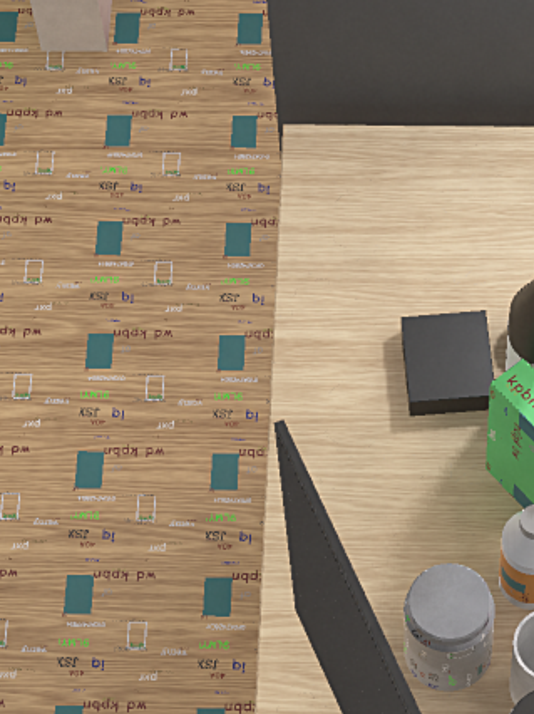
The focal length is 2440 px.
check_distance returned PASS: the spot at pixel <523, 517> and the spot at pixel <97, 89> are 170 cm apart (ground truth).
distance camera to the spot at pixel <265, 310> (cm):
356
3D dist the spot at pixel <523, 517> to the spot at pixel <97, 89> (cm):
170
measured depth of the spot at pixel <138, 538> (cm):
339
